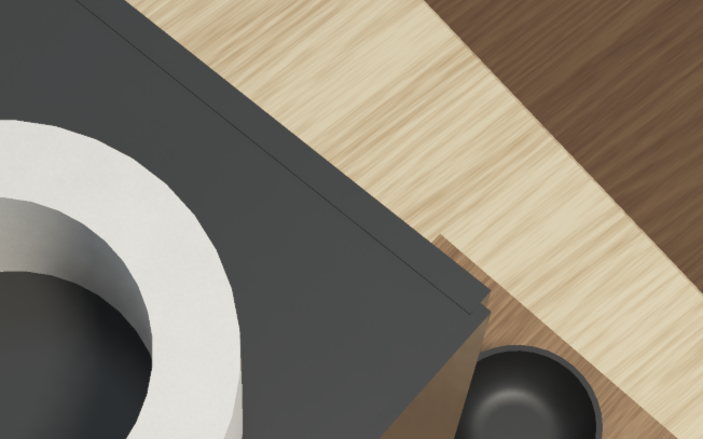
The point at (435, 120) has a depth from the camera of 1091 millimetres.
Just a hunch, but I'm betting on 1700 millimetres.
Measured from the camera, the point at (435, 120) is 1091 millimetres away.
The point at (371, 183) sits 1077 millimetres from the camera.
